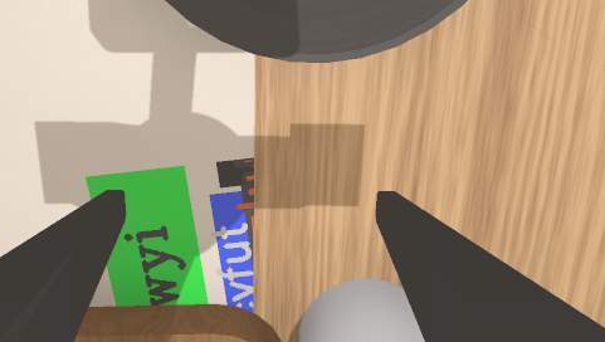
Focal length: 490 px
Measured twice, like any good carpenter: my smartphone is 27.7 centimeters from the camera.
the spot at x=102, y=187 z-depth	20 centimeters.
